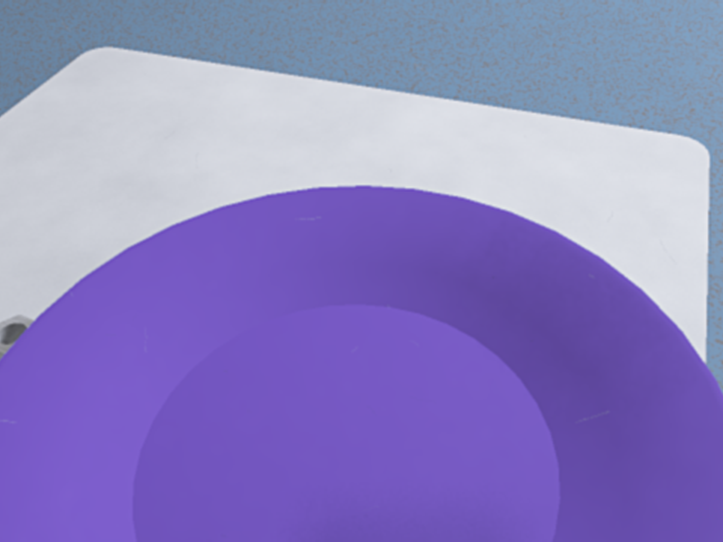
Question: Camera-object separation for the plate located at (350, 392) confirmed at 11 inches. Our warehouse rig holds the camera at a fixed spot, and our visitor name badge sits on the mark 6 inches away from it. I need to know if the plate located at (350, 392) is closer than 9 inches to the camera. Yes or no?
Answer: No

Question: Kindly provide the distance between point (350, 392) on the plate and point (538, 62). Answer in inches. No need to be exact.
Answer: 12 inches

